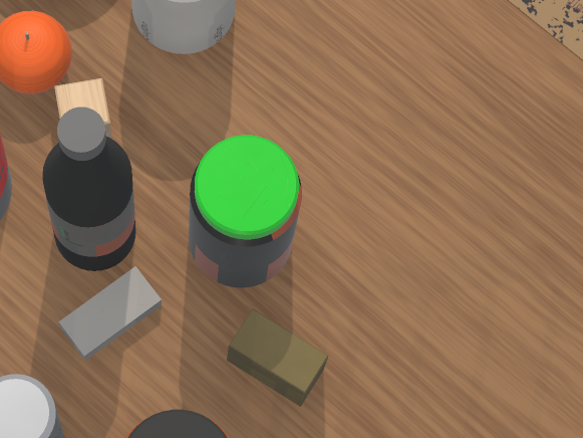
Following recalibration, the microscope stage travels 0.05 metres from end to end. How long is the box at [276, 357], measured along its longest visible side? 0.06 metres
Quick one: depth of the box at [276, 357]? 1.37 metres
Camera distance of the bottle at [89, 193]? 1.28 metres
